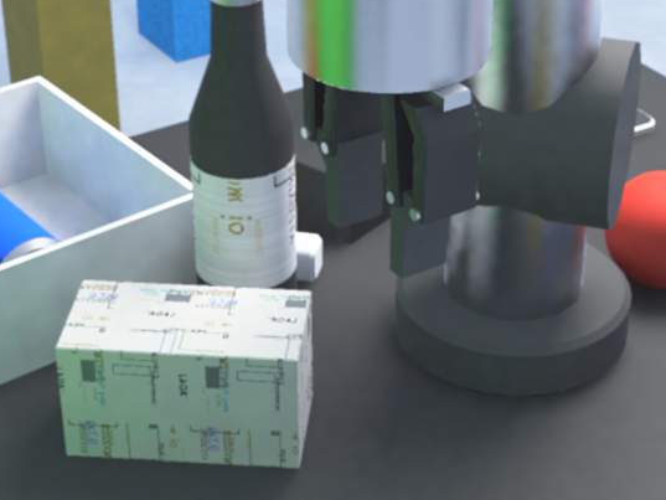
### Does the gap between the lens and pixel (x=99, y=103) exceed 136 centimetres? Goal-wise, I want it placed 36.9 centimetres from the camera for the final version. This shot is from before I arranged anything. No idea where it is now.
Yes

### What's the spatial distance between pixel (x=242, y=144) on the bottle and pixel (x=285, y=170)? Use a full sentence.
The direct distance between pixel (x=242, y=144) on the bottle and pixel (x=285, y=170) works out to 3.6 centimetres.

